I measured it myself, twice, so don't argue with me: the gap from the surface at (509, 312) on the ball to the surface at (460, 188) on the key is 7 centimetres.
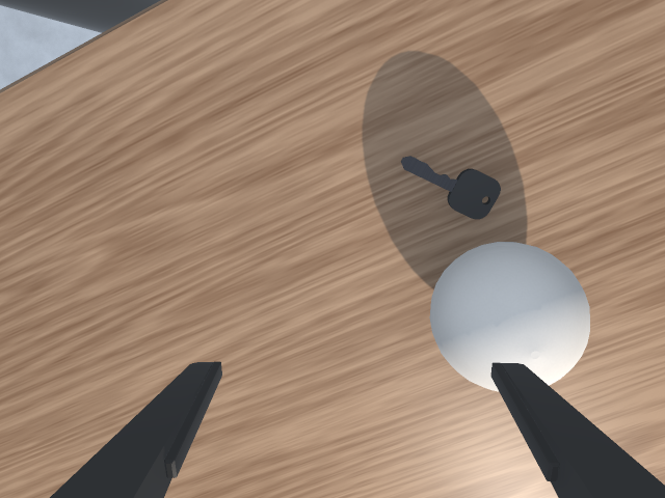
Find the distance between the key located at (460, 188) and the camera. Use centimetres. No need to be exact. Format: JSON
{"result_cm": 22}
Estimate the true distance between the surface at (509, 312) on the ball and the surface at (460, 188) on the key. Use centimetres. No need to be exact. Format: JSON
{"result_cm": 7}
